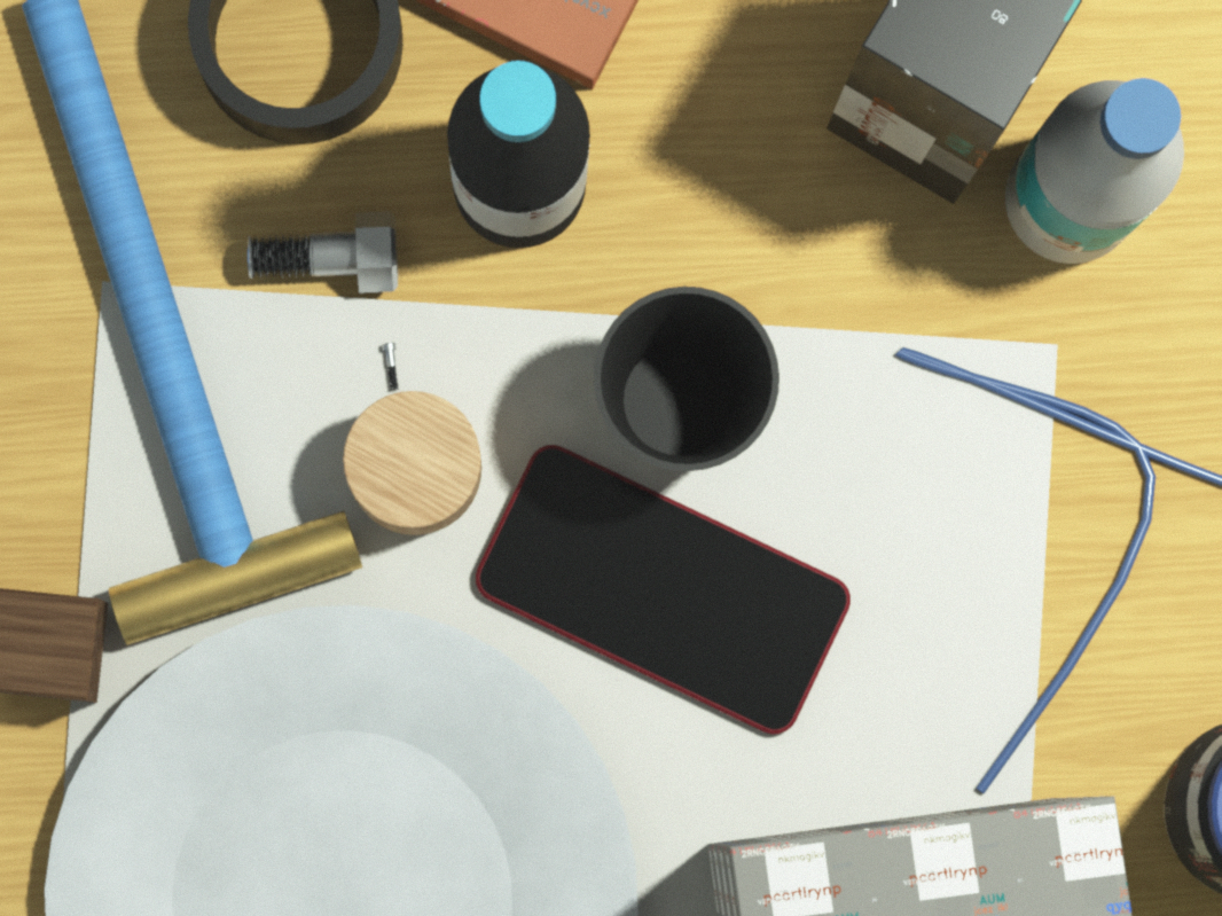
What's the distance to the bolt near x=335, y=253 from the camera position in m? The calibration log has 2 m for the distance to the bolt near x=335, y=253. 2 m
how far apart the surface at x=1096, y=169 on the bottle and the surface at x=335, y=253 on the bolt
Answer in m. 0.36 m
